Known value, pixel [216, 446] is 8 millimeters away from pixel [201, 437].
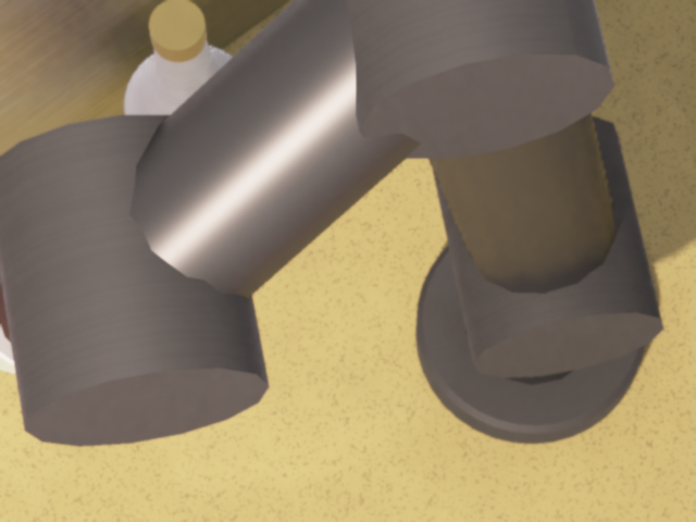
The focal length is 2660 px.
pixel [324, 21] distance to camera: 804 millimeters
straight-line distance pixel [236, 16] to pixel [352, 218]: 108 millimeters
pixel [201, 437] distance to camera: 1193 millimeters
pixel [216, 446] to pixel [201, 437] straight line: 8 millimeters
